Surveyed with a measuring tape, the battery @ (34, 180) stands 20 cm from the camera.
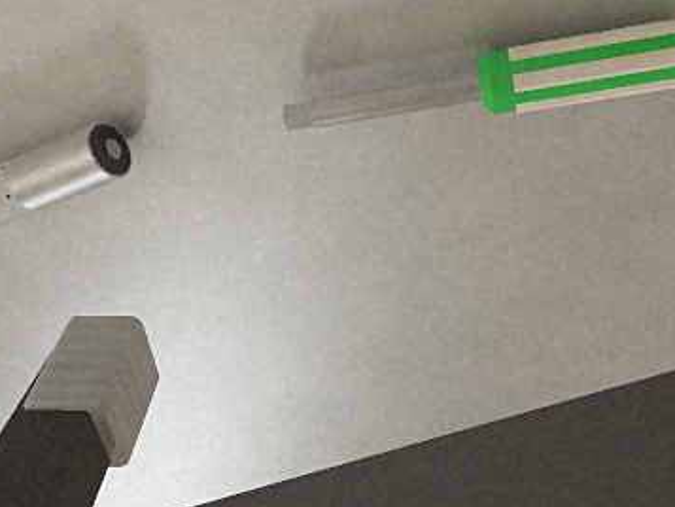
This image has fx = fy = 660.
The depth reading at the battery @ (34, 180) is 20 cm.
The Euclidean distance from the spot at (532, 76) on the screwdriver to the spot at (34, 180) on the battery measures 14.4 cm.
